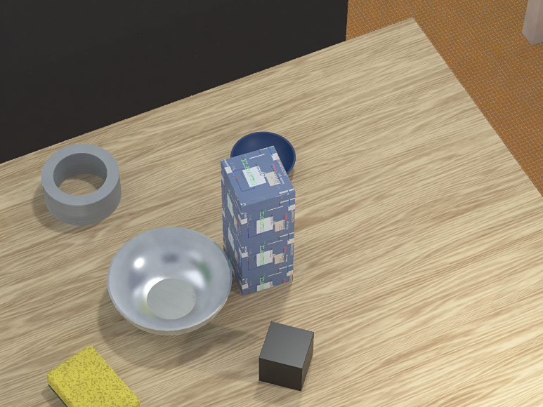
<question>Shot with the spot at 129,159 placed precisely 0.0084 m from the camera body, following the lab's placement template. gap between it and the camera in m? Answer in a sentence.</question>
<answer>Roughly 2.32 m. The 0.0084 m figure must have the wrong number or unit.</answer>
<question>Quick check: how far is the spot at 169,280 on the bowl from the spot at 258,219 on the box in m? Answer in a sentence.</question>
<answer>I'd say 0.2 m.</answer>
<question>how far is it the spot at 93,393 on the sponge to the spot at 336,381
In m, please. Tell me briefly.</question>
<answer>Close to 0.32 m.</answer>
